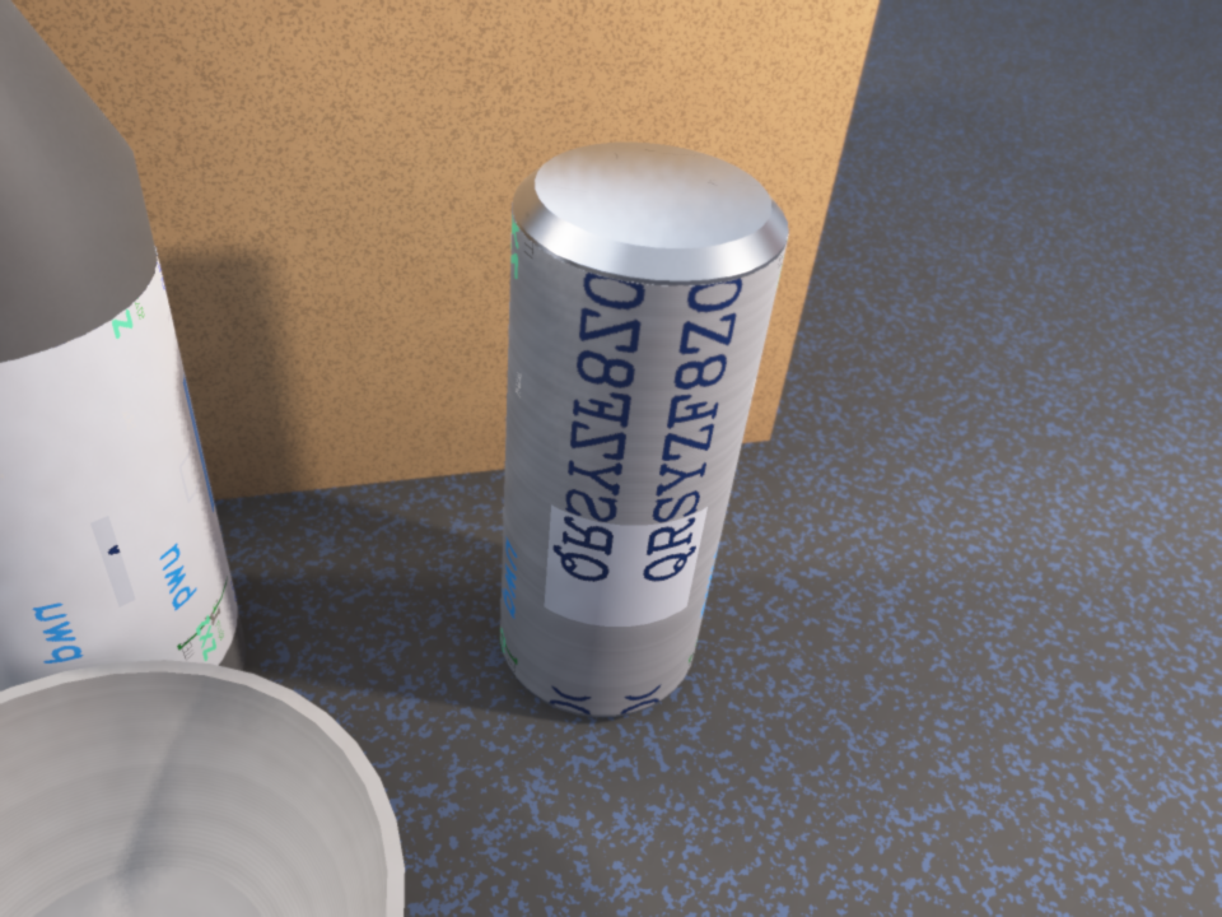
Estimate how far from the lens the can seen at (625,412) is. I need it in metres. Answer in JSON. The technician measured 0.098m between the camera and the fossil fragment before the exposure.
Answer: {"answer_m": 0.187}
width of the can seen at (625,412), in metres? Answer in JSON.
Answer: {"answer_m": 0.049}
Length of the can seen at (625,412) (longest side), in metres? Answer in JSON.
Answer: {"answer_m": 0.137}
